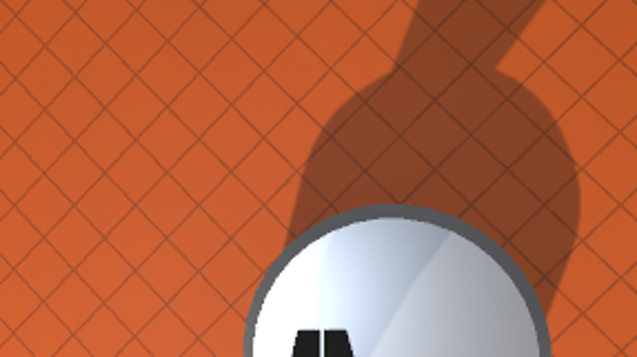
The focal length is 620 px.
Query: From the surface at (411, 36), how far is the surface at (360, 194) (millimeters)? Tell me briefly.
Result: Close to 54 mm.
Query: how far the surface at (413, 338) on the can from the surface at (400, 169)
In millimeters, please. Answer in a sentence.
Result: It comes to 59 mm.
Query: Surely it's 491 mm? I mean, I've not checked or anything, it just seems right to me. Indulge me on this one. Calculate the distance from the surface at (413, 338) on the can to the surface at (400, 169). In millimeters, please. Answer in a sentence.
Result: They're about 59 mm apart.
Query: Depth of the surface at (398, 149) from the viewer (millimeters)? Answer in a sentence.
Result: That's 204 mm.
